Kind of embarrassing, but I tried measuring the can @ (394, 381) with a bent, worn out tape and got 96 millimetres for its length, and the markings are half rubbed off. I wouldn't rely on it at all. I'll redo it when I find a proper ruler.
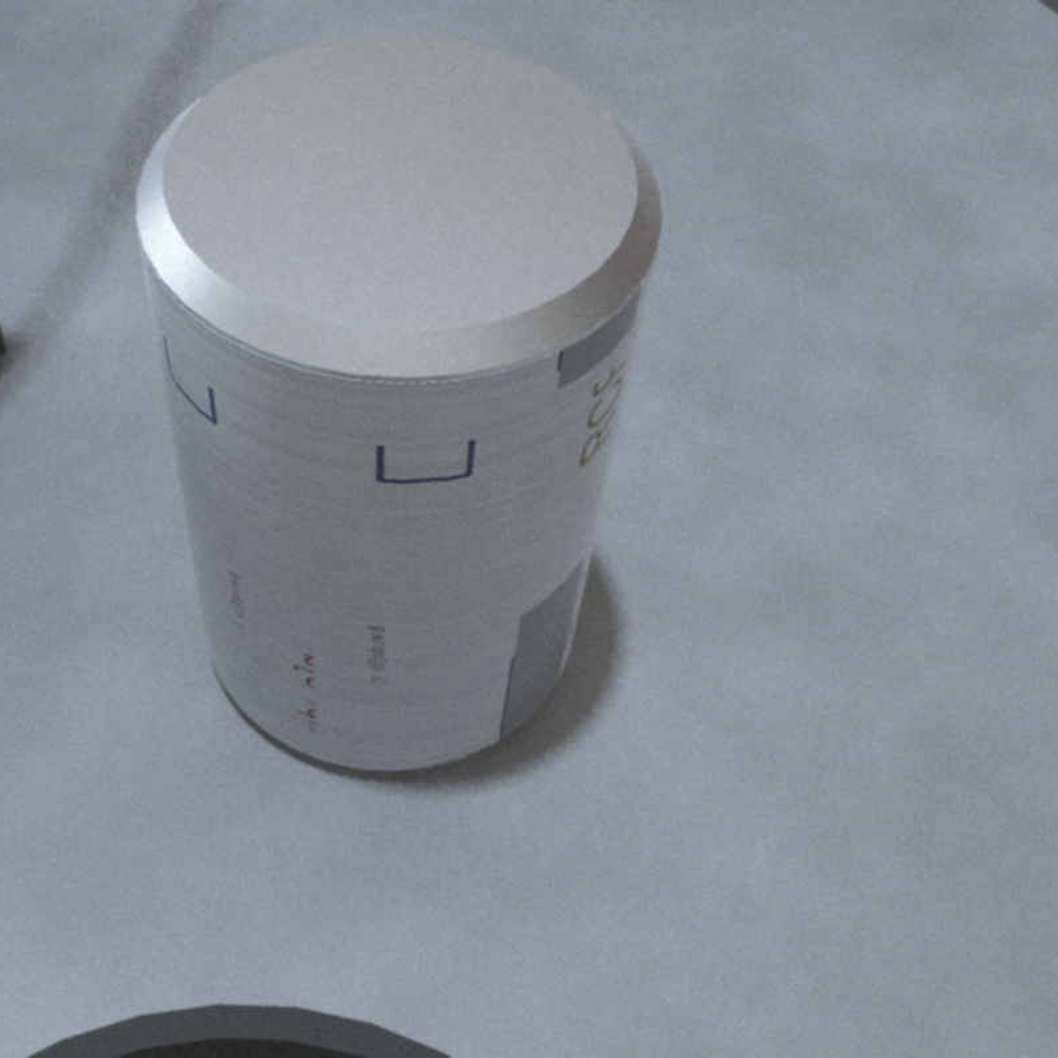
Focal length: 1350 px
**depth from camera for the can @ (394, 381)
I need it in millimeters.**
169 millimetres.

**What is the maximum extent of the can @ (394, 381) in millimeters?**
124 millimetres.

